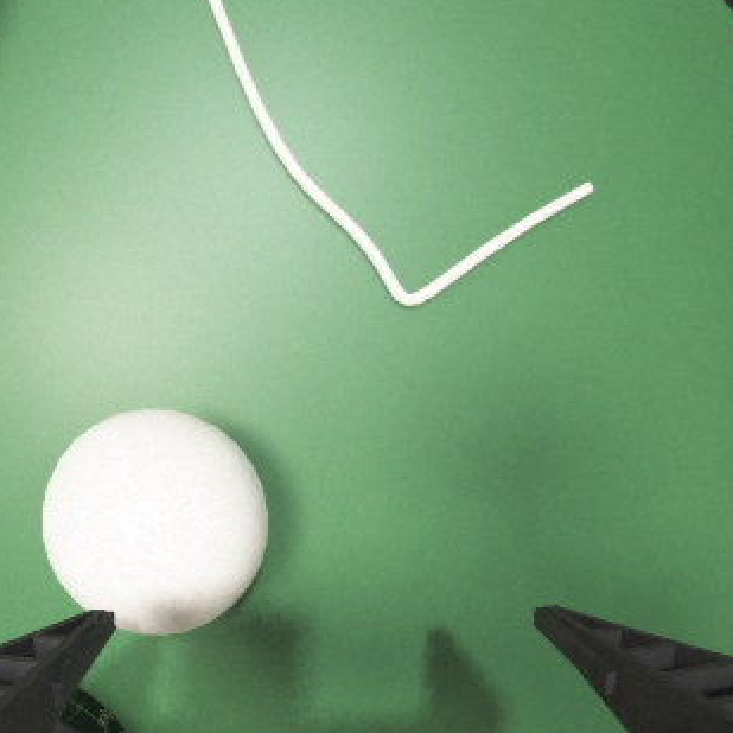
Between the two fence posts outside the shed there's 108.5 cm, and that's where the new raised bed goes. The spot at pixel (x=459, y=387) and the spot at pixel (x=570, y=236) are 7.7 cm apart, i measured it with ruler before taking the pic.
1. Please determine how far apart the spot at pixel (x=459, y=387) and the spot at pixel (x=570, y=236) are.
7.7 cm
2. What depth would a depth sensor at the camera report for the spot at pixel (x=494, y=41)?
approximately 24.7 cm
